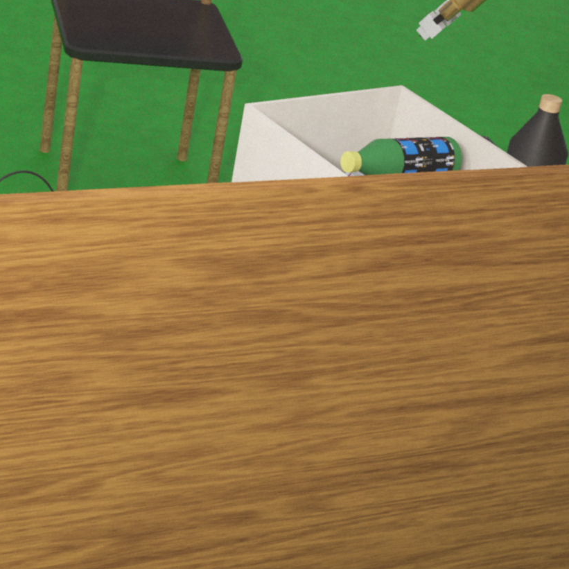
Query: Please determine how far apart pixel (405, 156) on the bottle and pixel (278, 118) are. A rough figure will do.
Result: roughly 0.2 metres
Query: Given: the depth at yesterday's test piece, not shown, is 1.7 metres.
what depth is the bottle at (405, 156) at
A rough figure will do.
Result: roughly 2.4 metres
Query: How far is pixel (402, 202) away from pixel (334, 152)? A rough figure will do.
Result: roughly 0.7 metres
